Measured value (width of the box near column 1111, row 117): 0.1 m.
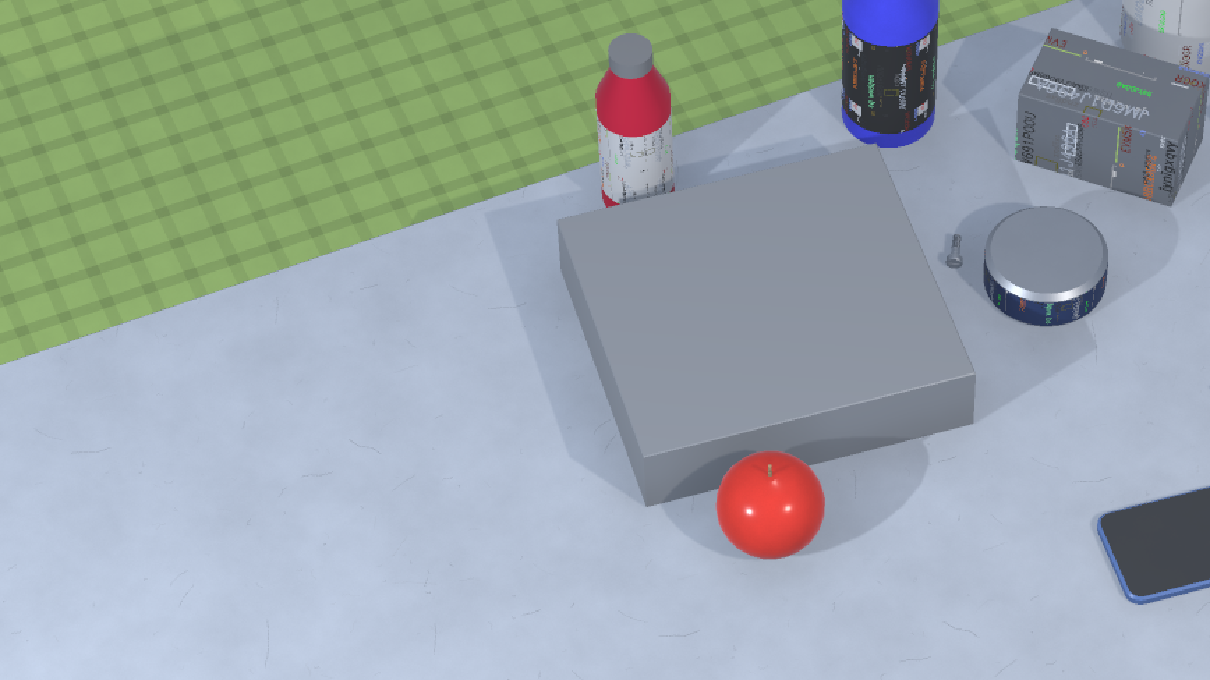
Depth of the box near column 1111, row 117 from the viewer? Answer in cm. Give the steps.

Real span = 10.0 cm (your figure)
Endpoints: (1021, 89), (1198, 143)
Span in pixels = √((1198 − 1021)² + (143 − 89)²) = 185 px
Focal length ≈ 4080 px
Distance from the camera = focal length × real span / span in pixels = 4080 × 10.0 / 185 = 220.5 cm
